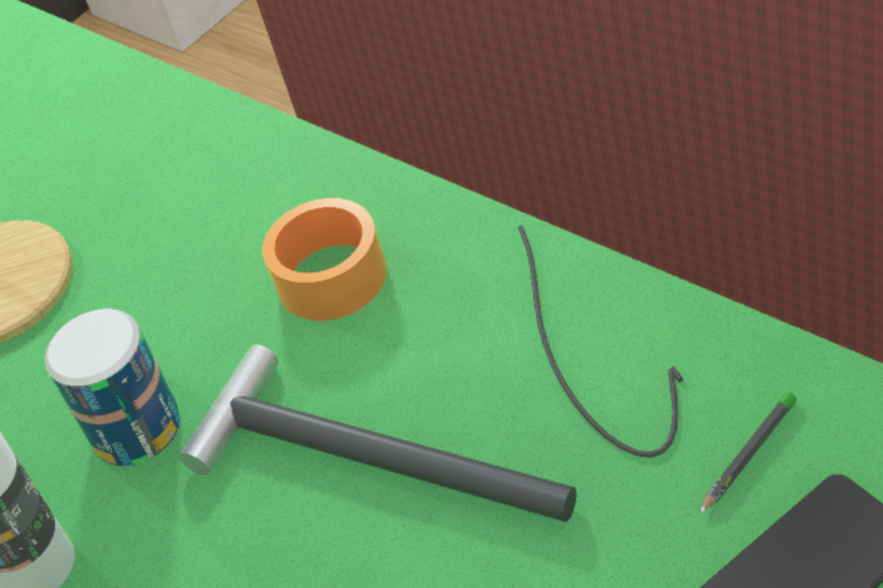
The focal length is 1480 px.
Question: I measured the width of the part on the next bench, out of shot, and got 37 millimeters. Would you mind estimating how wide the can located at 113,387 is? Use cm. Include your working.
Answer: Distance from the camera ≈ 112.2 cm
Opposite edges: (70, 409), (157, 366)
Size in the image = sqrt((157 - 70)^2 + (409 - 366)^2) = 97 px
Actual size = distance from the camera * size in the image / focal length = 112.2 * 97 / 1480 = 7.4 cm
